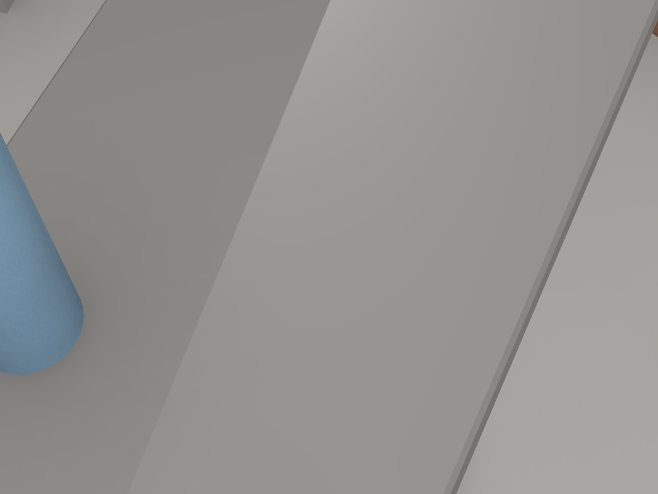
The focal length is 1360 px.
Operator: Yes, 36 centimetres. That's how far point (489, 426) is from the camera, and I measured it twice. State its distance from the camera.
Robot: 36 centimetres
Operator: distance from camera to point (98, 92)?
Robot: 28.8 centimetres
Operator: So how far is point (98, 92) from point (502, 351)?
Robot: 10.4 centimetres
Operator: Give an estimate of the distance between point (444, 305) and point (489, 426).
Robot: 11.4 centimetres
